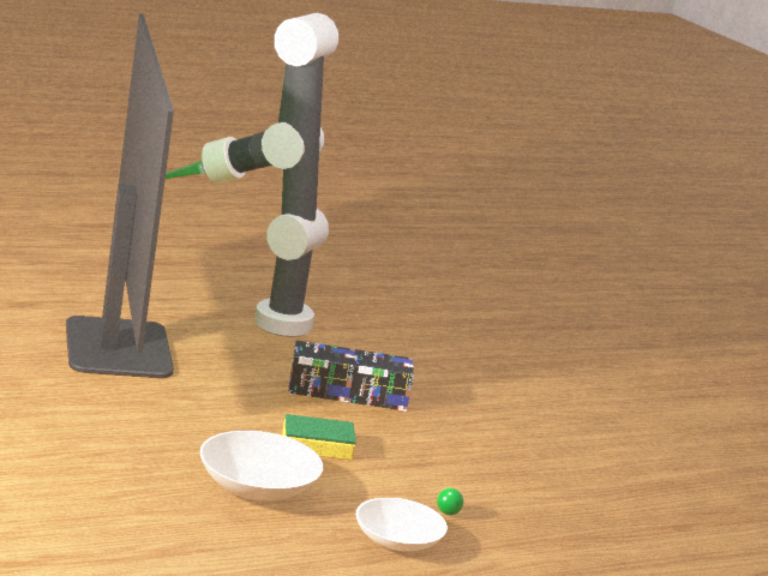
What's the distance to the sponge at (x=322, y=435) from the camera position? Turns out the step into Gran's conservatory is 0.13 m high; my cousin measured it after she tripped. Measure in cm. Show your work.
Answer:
True size ≈ 11.3 cm
Edge pixels: (282, 432), (356, 441)
Apparent size = sqrt((356 - 282)^2 + (441 - 432)^2) = 75 px
Focal length ≈ 1700 px
Distance from the camera = focal length * true size / apparent size = 1700 * 11.3 / 75 = 256.1 cm
